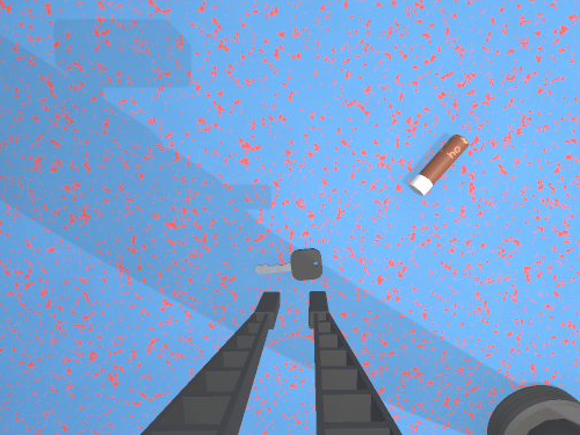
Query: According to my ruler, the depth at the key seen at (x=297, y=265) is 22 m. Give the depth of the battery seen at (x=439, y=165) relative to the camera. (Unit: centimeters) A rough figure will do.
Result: 19 cm
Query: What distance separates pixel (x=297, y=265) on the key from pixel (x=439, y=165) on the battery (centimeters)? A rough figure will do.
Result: 14 cm
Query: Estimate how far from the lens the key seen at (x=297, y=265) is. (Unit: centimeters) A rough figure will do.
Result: Roughly 22 cm. The 22 m figure must have the wrong number or unit.
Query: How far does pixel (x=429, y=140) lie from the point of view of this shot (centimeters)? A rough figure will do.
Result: 20 cm
